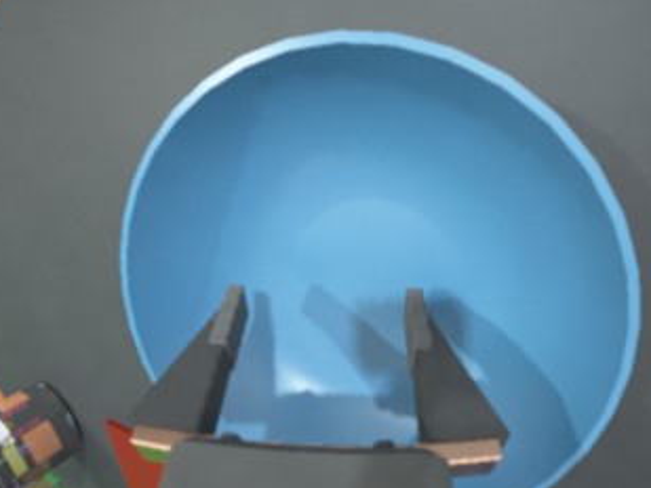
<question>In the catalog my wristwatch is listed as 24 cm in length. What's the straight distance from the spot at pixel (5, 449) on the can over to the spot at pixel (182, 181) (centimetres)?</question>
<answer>25.3cm</answer>
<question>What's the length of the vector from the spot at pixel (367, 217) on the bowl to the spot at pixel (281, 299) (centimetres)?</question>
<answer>5.1cm</answer>
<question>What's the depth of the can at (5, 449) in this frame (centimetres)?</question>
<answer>21.5cm</answer>
